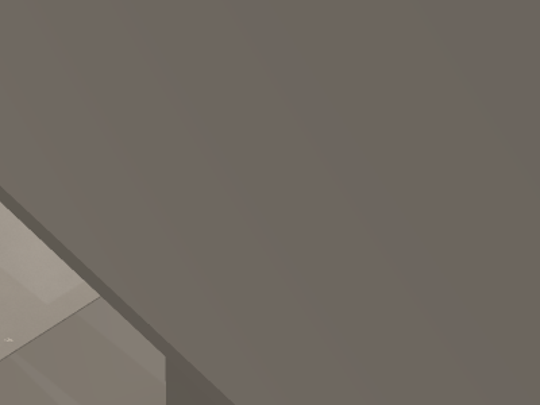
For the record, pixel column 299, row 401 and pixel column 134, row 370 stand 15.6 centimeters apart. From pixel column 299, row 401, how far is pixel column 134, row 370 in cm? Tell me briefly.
That's given as 15.6cm.
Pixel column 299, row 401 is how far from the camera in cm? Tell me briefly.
The depth is 88.7cm.
